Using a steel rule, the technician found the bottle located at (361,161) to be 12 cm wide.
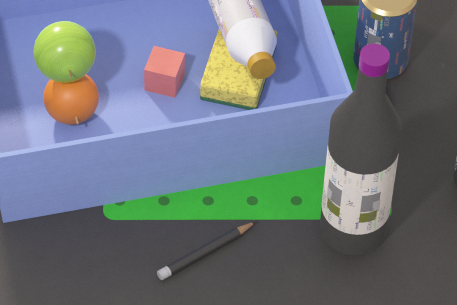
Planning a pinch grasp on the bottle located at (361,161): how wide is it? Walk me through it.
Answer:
True size = 12.0 cm (as stated)
There's nothing to calculate: the width is 12.0 cm.
